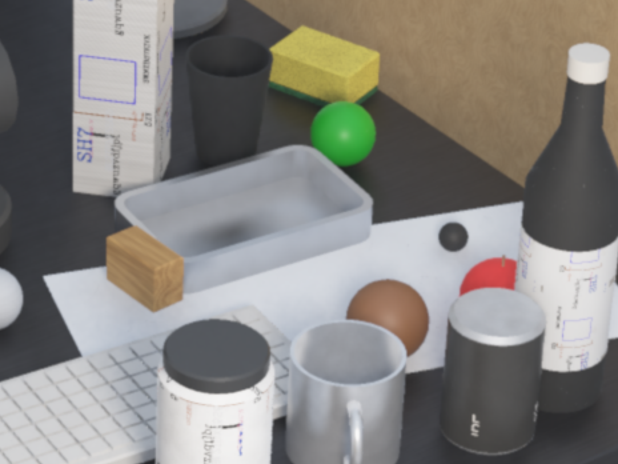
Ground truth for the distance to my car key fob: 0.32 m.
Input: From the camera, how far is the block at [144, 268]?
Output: 2.49 m
